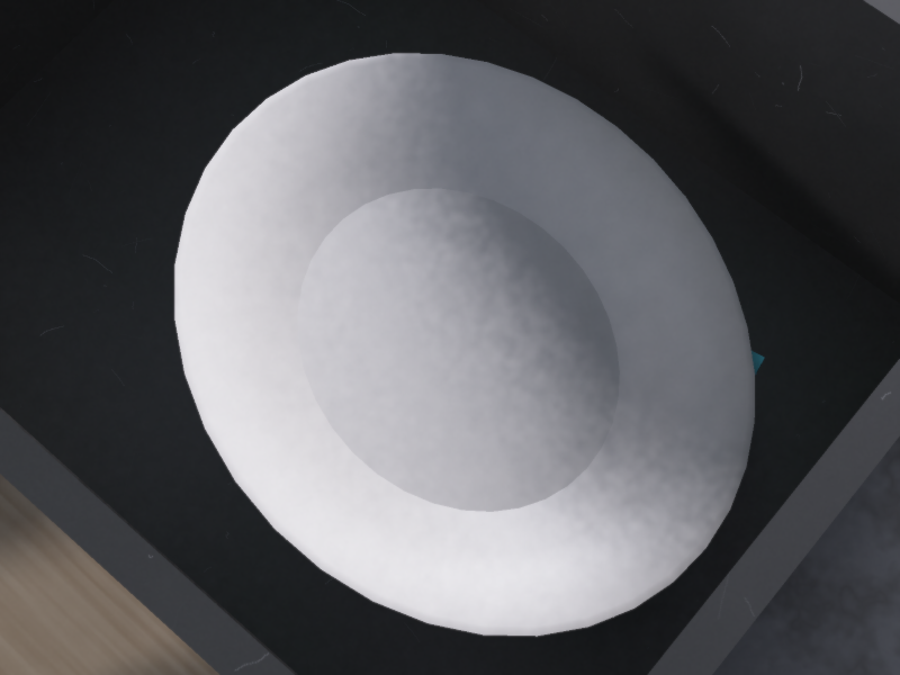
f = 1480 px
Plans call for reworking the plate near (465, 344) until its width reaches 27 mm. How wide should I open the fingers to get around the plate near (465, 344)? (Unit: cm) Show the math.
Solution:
Depth ≈ 49.9 cm
Edge pixels: (241, 121), (687, 566)
Size in the image = √((687 - 241)² + (566 - 121)²) = 630 px
Physical size = depth · size in the image / focal length = 49.9 · 630 / 1480 = 21.2 cm
